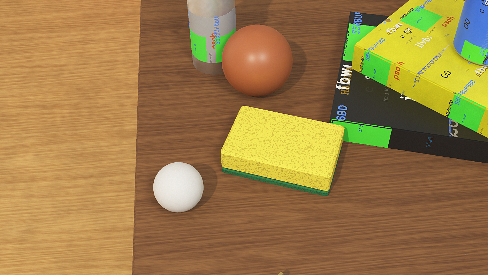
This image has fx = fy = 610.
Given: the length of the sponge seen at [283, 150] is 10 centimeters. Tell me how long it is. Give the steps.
True size = 10.0 cm (as stated)
There's nothing to calculate: the length is 10.0 cm.
